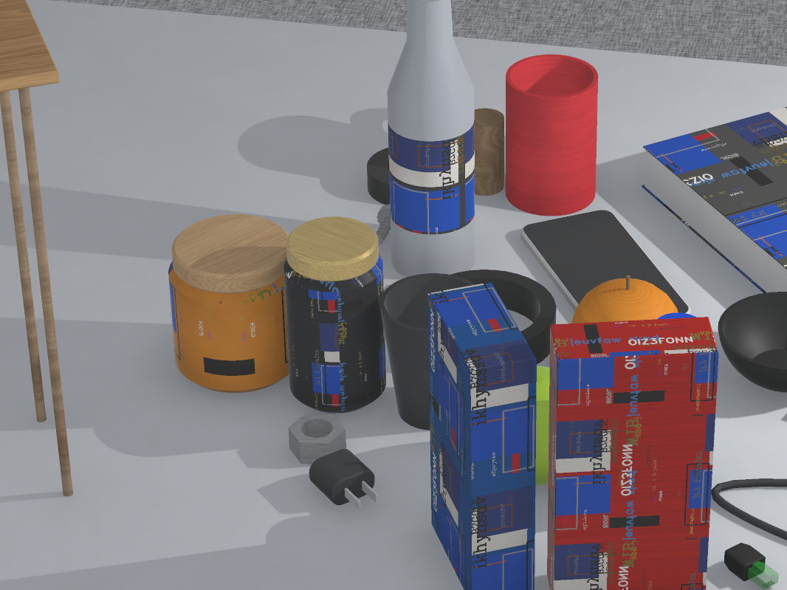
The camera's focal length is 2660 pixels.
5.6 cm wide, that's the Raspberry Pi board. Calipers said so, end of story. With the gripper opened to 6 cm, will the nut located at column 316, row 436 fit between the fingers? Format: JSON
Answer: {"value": true}
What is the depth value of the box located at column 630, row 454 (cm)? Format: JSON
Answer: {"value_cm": 152}
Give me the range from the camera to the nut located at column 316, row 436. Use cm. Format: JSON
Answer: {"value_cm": 173}
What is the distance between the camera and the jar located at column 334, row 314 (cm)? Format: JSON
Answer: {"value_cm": 171}
